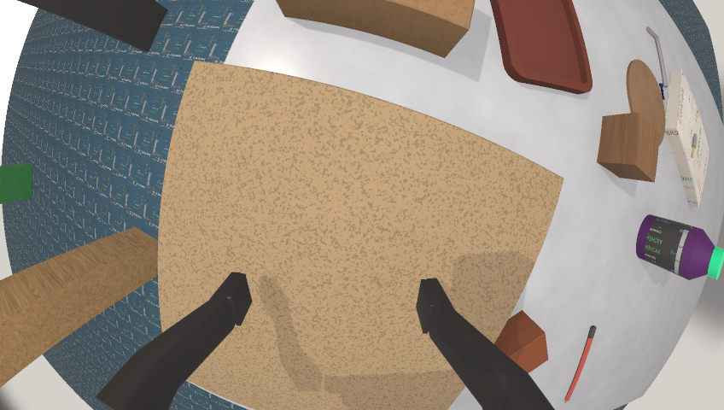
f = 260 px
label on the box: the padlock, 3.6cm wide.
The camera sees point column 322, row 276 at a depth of 12.3cm.
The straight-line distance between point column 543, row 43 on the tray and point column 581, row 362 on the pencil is 34.5cm.
